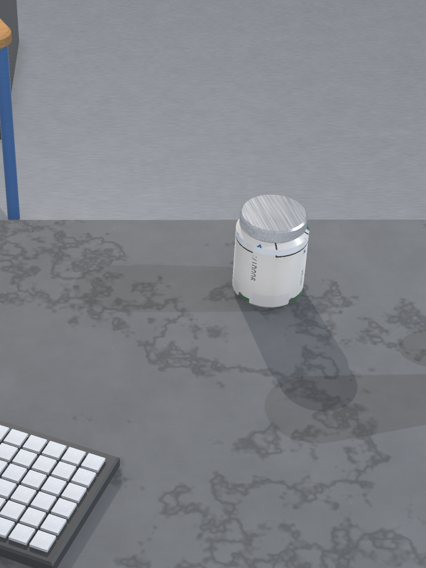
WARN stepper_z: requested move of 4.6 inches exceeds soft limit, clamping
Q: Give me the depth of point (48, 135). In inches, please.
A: 118 inches
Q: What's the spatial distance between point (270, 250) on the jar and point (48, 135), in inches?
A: 74.9 inches
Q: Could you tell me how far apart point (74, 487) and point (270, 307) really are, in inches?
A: 12.8 inches
